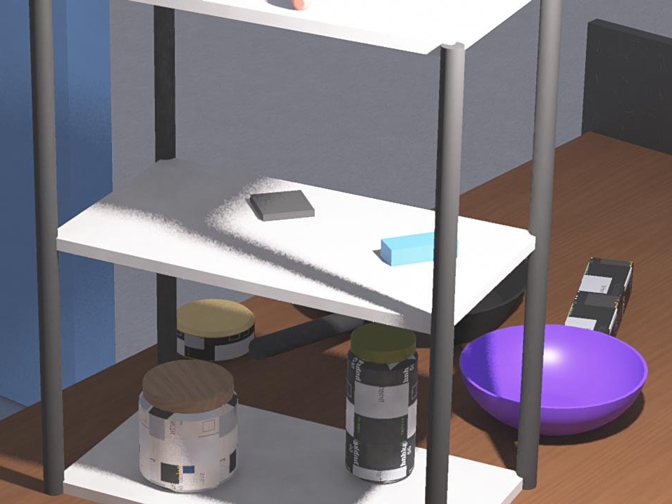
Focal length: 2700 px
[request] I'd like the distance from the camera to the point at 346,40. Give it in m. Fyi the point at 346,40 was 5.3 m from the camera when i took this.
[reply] 5.3 m
